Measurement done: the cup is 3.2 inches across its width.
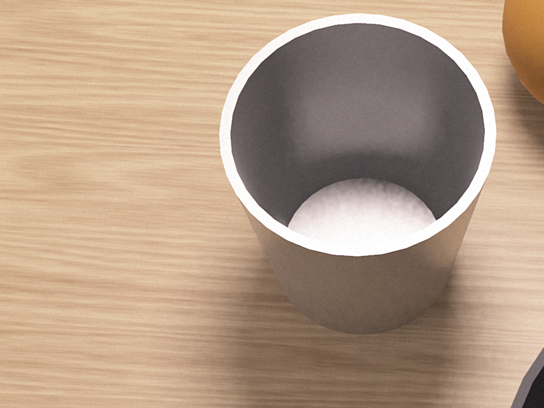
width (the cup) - 3.2 inches.
